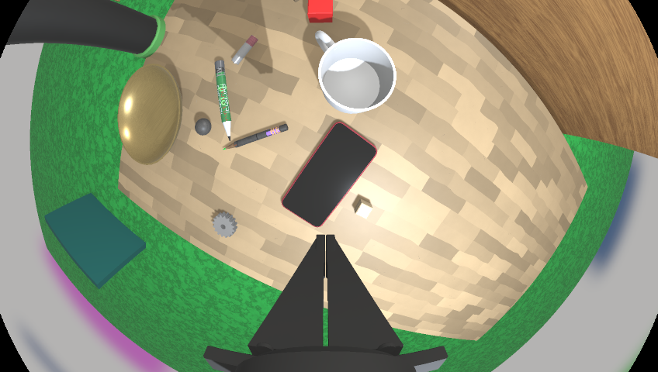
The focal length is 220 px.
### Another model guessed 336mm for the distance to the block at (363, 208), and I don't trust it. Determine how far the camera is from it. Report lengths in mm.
about 331mm

